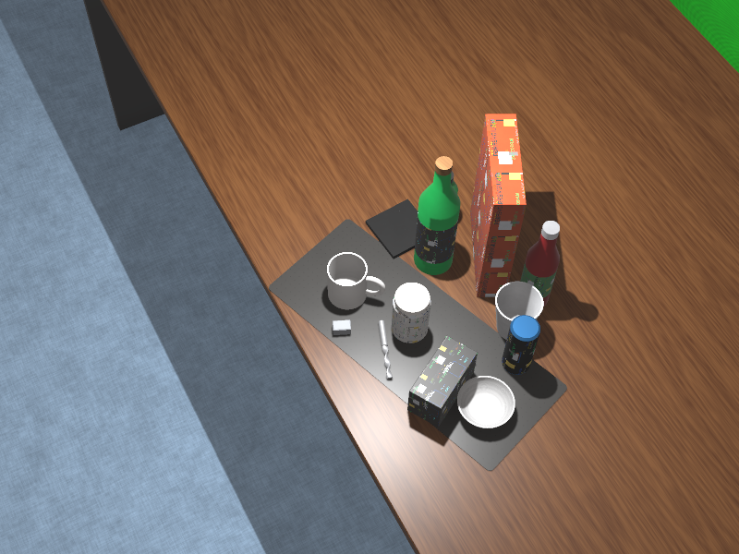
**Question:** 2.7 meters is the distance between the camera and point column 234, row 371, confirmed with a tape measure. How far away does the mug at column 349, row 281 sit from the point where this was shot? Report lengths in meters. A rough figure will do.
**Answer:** Depth: 2.1 meters.

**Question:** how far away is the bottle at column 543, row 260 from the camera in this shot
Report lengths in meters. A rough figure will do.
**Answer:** 1.9 meters.

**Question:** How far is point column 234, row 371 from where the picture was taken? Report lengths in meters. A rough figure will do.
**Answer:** 2.7 meters.

